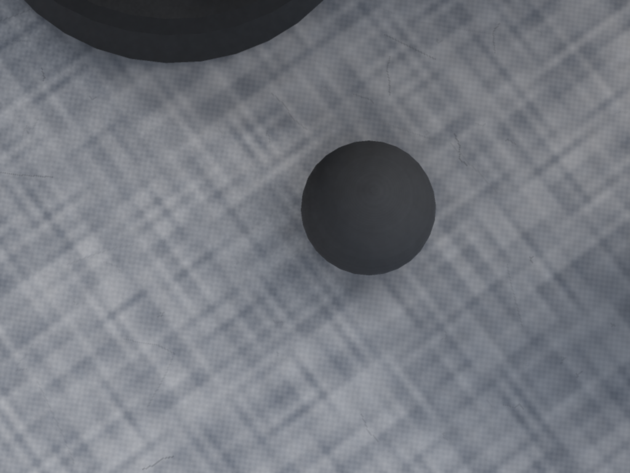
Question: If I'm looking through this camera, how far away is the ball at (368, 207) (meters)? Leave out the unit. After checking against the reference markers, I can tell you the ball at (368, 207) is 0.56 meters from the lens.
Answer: 0.56

